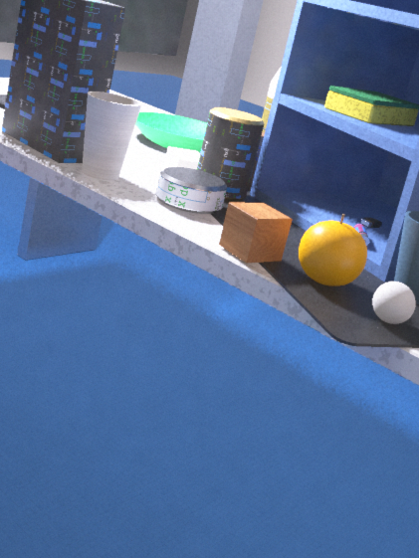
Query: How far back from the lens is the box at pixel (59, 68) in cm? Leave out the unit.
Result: 97
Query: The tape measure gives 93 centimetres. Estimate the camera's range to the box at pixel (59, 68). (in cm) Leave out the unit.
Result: 93
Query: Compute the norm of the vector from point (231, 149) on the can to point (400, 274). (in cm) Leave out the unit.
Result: 28
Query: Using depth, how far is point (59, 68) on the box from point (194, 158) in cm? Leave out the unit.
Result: 22
